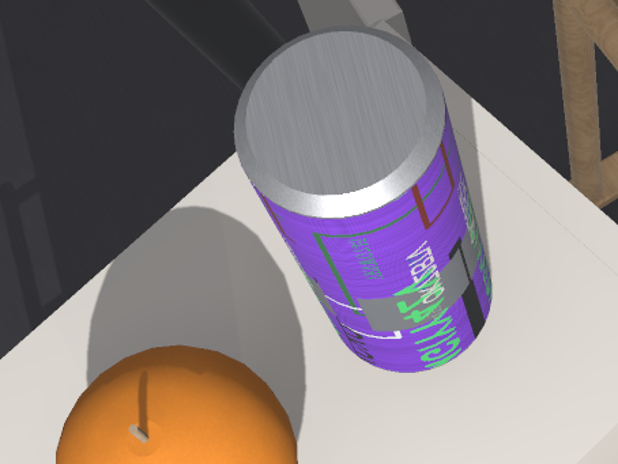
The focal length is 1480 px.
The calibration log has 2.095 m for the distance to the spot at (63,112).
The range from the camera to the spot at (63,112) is 2.095 m.
